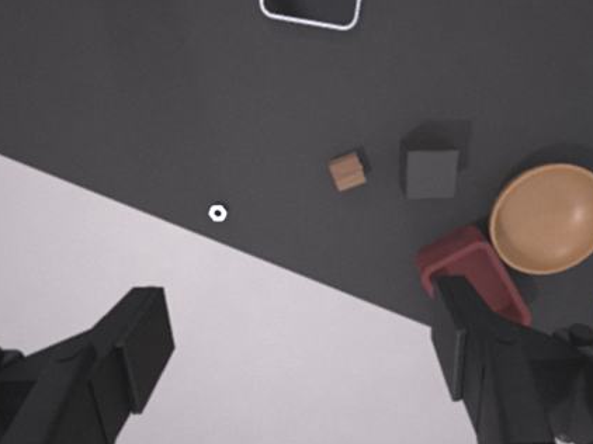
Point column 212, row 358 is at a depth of 50.7 inches.
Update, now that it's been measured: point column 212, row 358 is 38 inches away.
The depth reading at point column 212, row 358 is 38 inches.
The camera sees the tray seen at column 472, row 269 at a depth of 11.4 inches.
